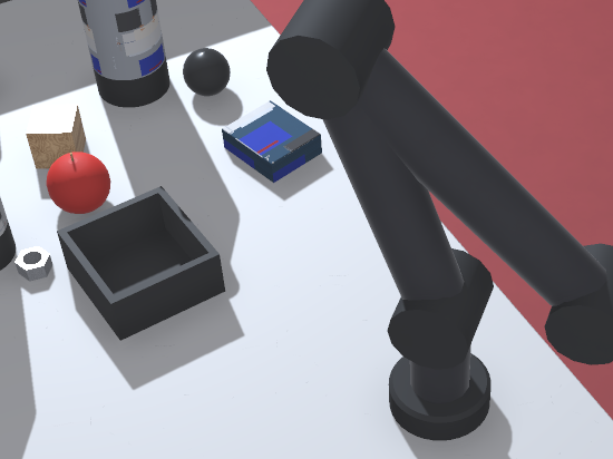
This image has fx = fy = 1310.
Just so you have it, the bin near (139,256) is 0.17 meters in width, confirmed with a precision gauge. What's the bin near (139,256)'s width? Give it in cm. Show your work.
True size ~ 17.0 cm, as given
So the width is 17.0 cm.
